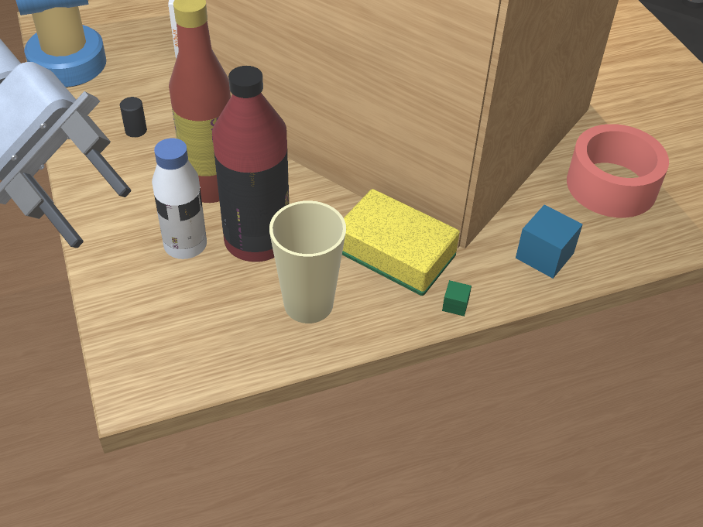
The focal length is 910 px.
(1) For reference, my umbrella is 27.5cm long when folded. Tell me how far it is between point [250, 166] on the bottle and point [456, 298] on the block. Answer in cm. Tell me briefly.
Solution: Somewhere around 23.4cm.
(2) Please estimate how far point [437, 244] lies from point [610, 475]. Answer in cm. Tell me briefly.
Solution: 99.2cm
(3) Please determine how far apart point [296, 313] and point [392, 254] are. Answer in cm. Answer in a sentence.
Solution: It's about 11.1cm.
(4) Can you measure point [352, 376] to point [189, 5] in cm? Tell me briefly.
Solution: Approximately 37.7cm.
